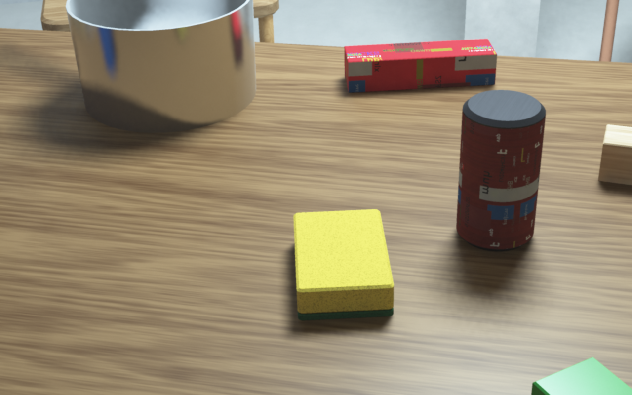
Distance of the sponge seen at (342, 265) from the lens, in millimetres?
~759mm

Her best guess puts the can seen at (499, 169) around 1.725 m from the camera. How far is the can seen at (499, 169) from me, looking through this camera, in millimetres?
~778mm

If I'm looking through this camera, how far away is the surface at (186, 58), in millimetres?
~994mm

